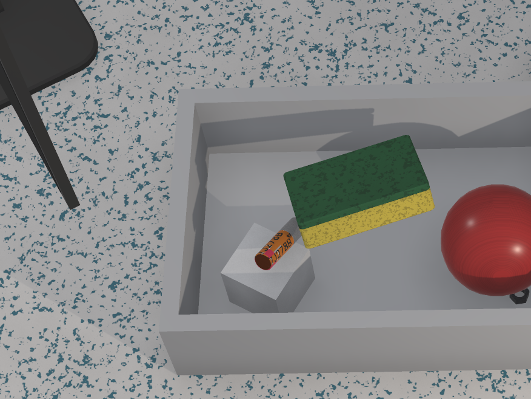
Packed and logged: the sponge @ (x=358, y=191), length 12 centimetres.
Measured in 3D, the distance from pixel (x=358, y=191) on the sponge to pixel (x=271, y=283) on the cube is 11 centimetres.
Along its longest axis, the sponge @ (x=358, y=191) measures 12 centimetres.
